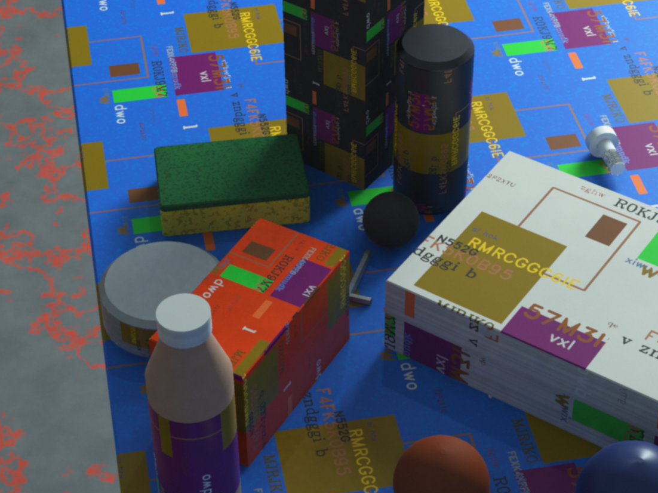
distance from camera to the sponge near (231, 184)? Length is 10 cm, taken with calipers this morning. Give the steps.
Physical size ≈ 10.0 cm, as given
Endpoints: (158, 191), (306, 177)
Size in the image = √((306 − 158)² + (191 − 177)²) = 149 px
Focal length ≈ 1680 px
Depth = focal length × physical size ÷ size in the image = 1680 × 10.0 ÷ 149 = 112.8 cm
